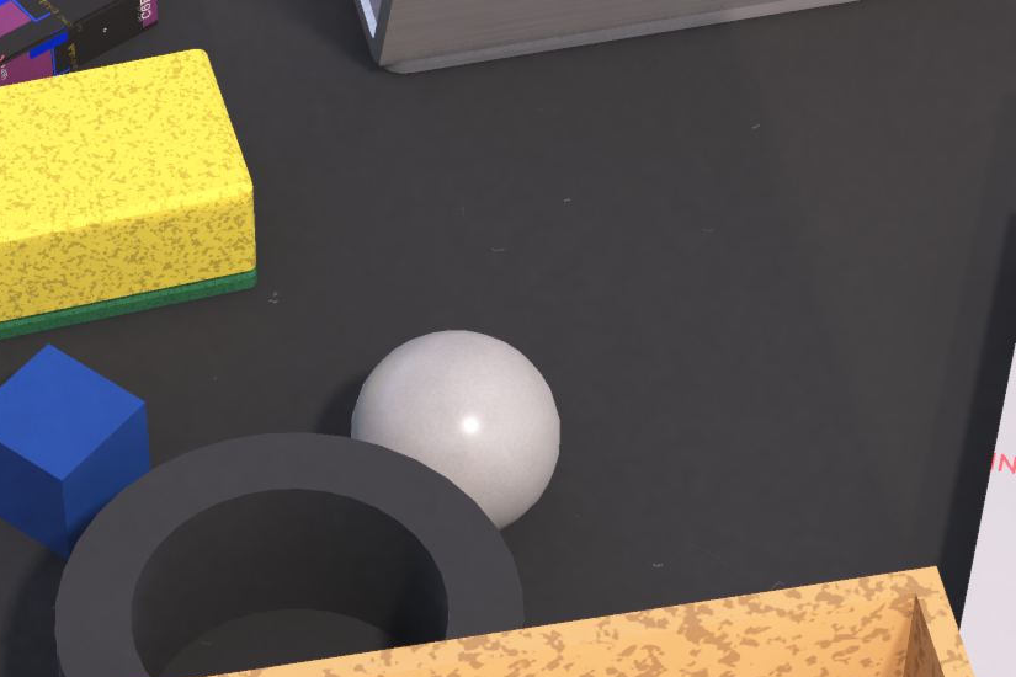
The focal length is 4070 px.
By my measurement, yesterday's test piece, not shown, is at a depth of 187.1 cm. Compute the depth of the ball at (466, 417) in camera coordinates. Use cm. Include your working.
Real size ≈ 5.1 cm
Edge pixels: (382, 361), (553, 468)
Size in the image = √((553 − 382)² + (468 − 361)²) = 202 px
Depth = focal length × real size ÷ size in the image = 4070 × 5.1 ÷ 202 = 102.8 cm
